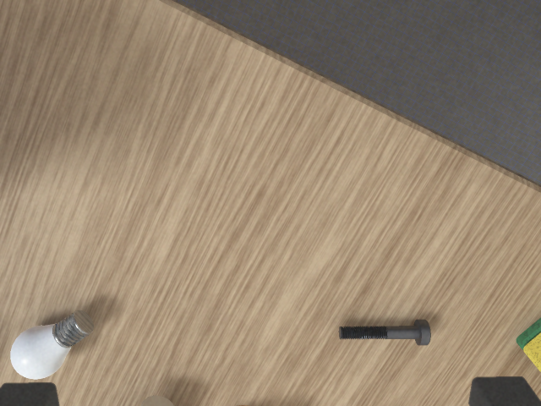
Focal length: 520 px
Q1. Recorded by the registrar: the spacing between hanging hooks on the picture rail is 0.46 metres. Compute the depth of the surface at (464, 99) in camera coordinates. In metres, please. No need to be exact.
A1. 1.06 metres

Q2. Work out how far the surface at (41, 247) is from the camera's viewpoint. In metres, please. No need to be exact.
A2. 0.22 metres

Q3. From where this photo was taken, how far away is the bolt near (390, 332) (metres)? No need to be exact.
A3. 0.23 metres

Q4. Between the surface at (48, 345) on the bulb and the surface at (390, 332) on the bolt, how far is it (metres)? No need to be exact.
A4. 0.15 metres

